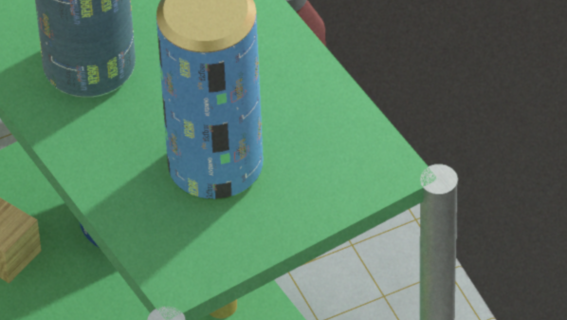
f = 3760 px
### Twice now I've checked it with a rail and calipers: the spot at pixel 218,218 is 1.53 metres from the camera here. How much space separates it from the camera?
1.53 metres

